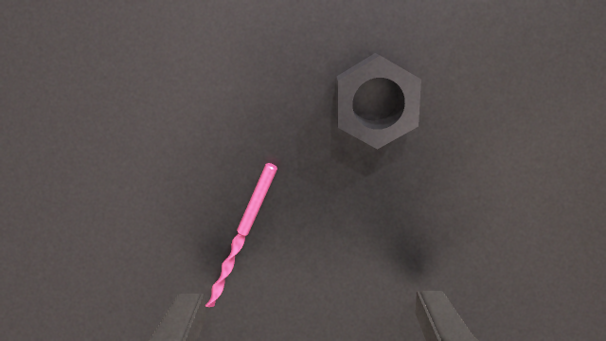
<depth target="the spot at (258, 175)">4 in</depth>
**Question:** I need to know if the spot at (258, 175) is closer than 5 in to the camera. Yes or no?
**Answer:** yes

